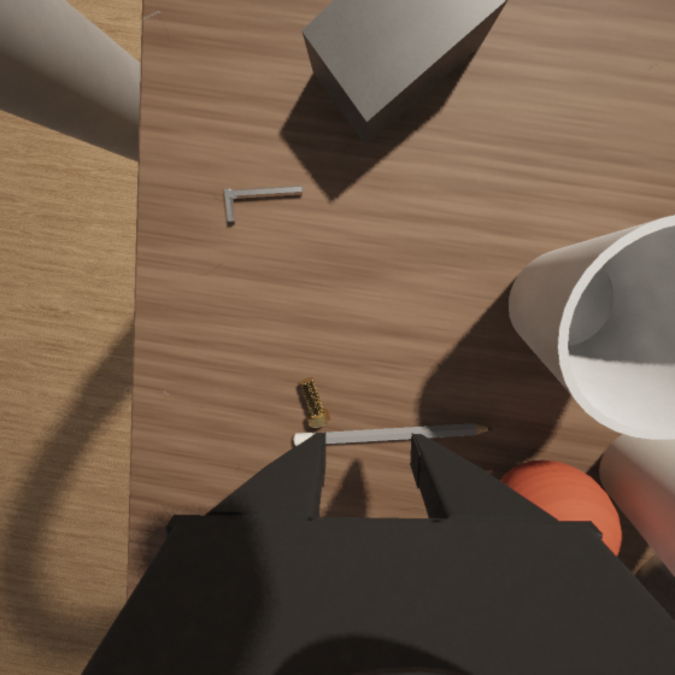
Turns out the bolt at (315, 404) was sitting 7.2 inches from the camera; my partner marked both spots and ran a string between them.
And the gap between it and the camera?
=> The bolt at (315, 404) has a depth from the camera of 7.2 inches.
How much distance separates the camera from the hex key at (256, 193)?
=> The camera sees the hex key at (256, 193) at a depth of 6.6 inches.
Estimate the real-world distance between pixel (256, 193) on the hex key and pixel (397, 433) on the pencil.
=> Going straight from pixel (256, 193) on the hex key to pixel (397, 433) on the pencil covers 5 inches.
